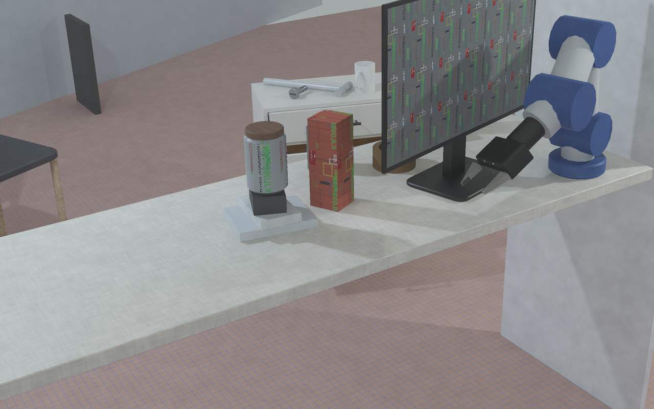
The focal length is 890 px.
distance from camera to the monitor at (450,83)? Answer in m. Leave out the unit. 1.95
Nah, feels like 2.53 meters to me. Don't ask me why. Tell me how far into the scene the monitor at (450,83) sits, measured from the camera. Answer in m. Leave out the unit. 1.95
